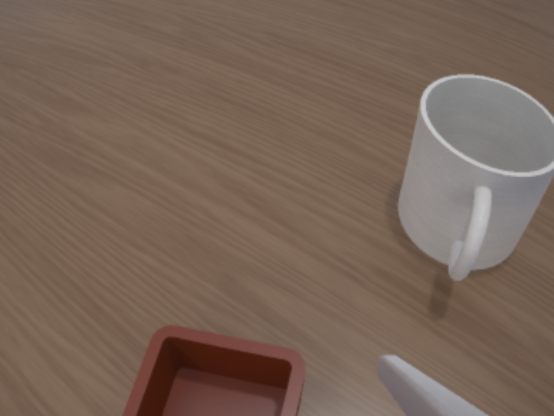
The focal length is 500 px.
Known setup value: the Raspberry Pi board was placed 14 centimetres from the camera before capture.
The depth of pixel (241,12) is 54.1 centimetres.
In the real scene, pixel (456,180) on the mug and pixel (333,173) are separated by 11.8 centimetres, point to point.
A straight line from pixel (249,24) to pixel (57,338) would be 38.6 centimetres long.
